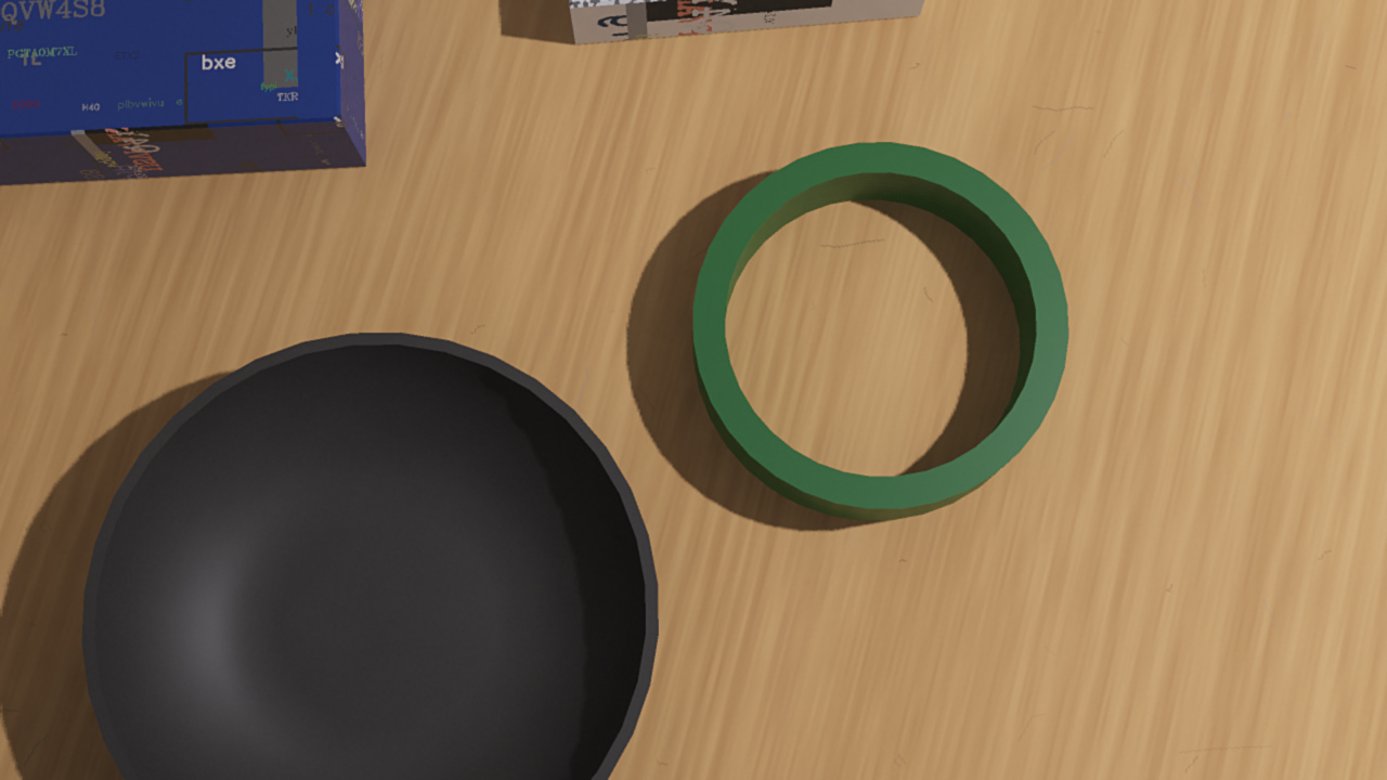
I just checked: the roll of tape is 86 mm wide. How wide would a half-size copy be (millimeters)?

43 mm

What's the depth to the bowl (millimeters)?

448 mm

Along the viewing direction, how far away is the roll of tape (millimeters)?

455 mm

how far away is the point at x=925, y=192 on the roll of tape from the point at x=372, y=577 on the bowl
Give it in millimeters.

159 mm

